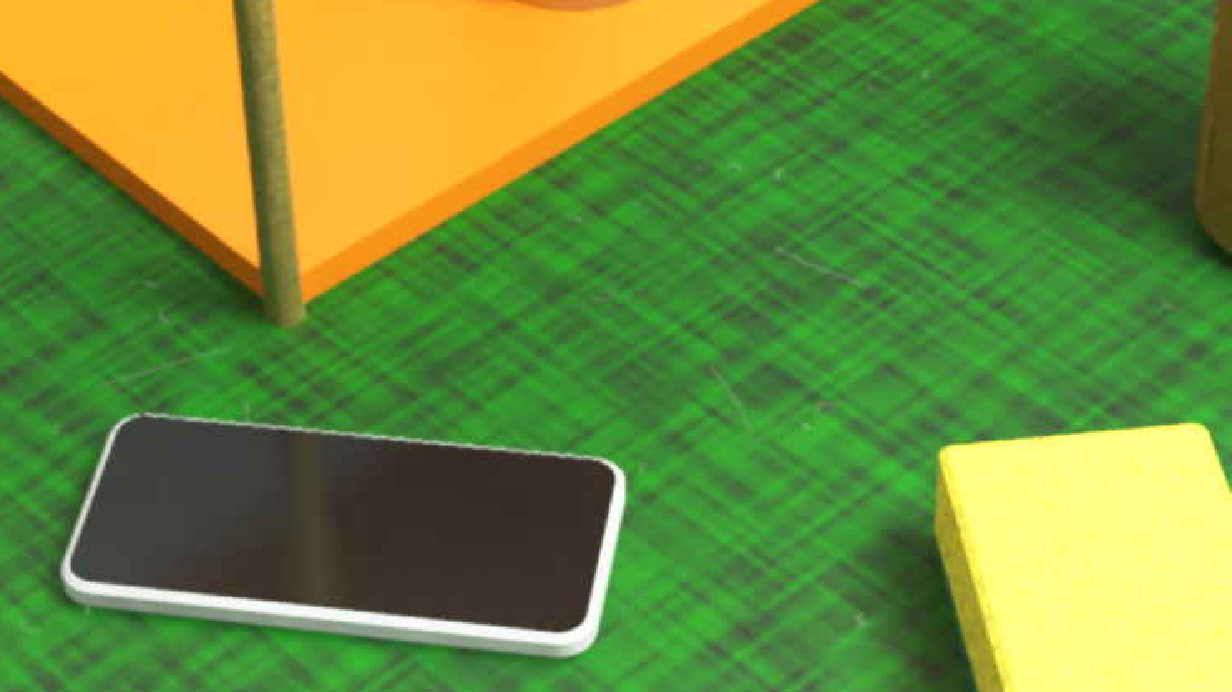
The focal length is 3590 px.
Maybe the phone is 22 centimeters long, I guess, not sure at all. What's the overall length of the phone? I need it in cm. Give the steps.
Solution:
Depth ≈ 94.4 cm
Edge pixels: (85, 504), (610, 561)
Apparent size = √((610 - 85)² + (561 - 504)²) = 528 px
Actual size = depth × apparent size / focal length = 94.4 × 528 / 3590 = 13.9 cm
